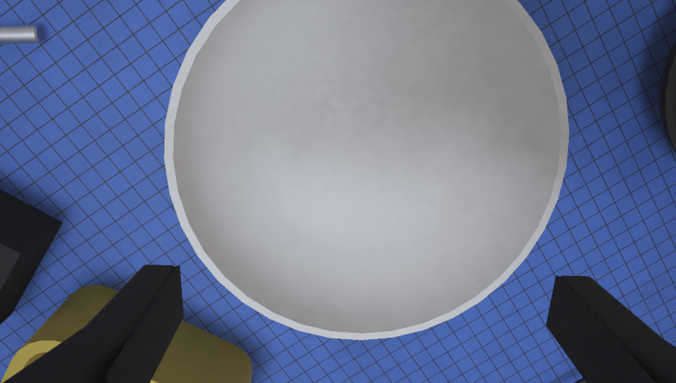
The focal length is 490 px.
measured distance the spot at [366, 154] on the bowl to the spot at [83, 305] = 13.7cm.
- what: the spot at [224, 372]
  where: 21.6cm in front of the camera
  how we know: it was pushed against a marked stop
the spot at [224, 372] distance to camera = 21.6cm.
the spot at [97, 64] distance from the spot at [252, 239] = 9.5cm.
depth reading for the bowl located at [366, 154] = 21.2cm.
